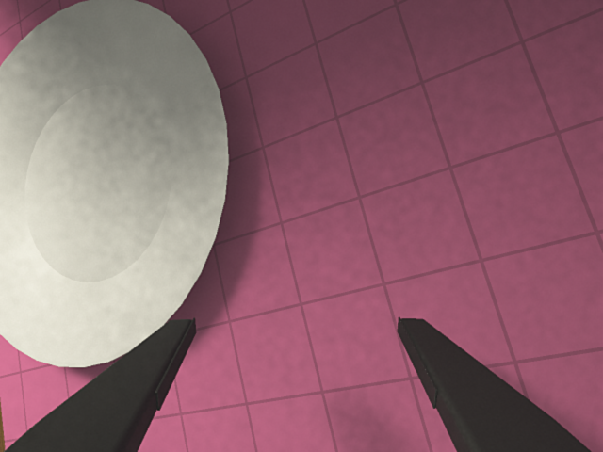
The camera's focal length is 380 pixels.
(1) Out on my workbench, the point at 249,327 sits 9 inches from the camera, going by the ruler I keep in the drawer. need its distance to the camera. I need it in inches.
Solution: 9 inches
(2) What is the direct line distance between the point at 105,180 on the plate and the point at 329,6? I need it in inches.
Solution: 8 inches
